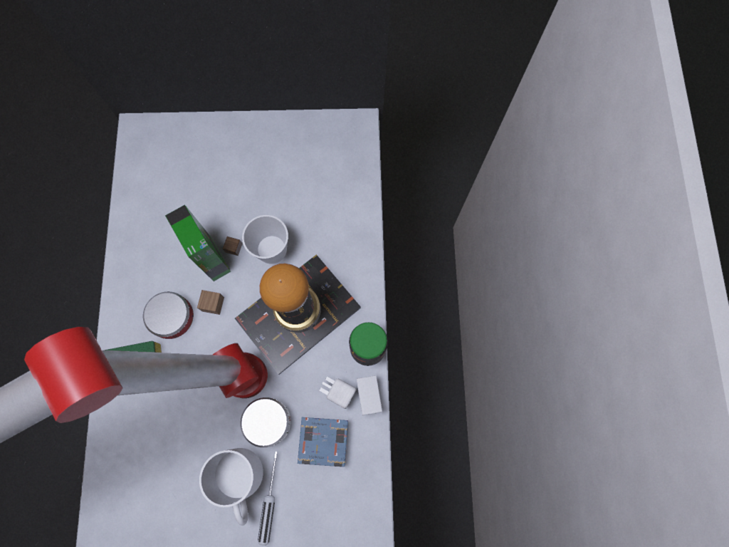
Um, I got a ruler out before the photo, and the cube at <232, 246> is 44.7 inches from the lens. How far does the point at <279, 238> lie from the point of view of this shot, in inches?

45.9

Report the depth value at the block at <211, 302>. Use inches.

43.1

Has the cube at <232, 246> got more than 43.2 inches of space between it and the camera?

Yes.

